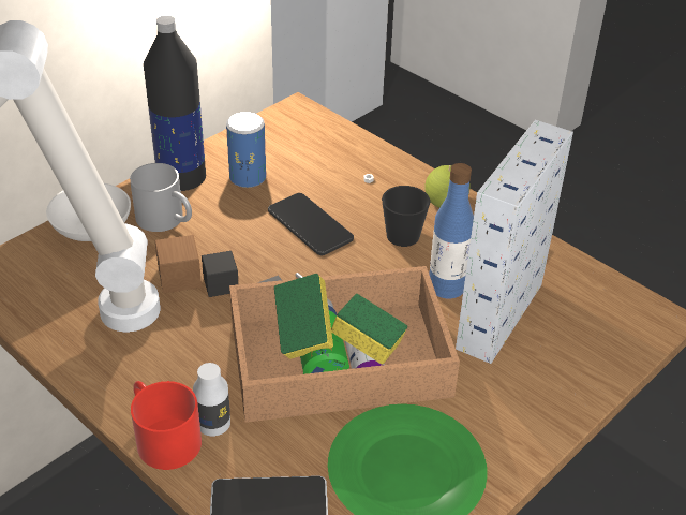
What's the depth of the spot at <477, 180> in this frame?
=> 3 metres
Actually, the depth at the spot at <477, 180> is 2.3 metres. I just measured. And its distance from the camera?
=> 2.3 metres
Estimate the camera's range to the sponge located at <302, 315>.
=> 1.1 metres
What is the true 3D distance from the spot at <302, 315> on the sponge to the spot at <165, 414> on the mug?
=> 0.2 metres
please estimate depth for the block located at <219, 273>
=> 1.2 metres
